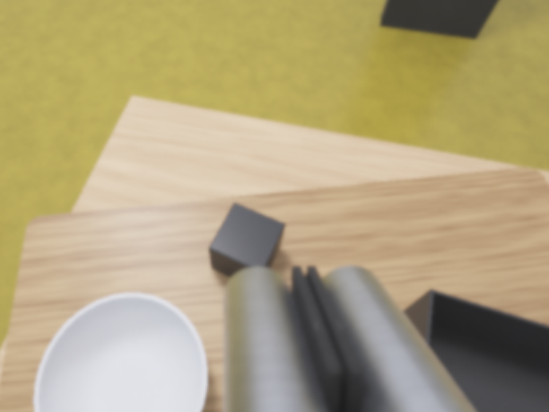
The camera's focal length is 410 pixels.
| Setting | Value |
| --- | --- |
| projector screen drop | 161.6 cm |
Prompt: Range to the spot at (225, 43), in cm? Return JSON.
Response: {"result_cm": 153.7}

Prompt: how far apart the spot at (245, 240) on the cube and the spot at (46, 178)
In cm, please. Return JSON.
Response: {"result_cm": 105.4}

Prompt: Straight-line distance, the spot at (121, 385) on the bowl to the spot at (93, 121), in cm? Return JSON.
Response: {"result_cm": 115.1}

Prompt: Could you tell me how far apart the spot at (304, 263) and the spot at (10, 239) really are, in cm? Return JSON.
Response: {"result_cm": 100.7}

